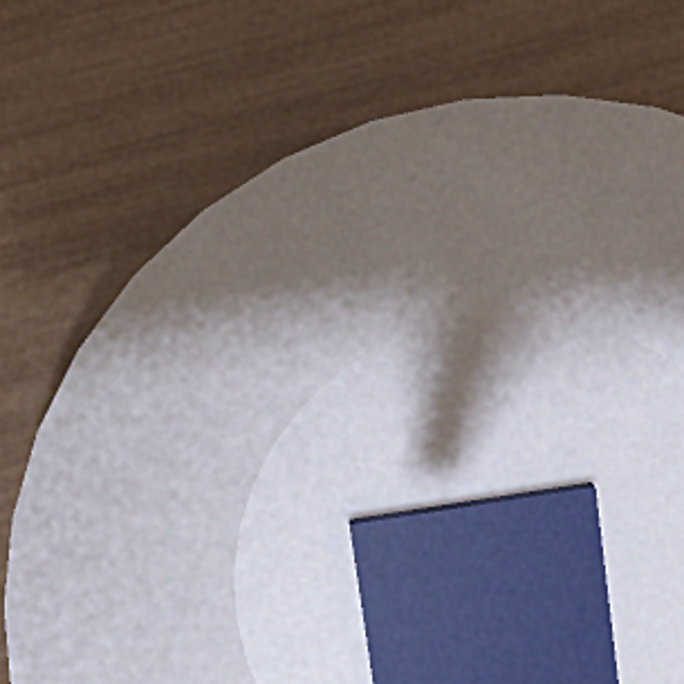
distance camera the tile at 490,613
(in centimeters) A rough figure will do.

23cm

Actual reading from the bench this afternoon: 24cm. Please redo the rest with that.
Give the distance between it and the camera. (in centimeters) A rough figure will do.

24cm

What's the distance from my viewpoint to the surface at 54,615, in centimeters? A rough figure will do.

22cm

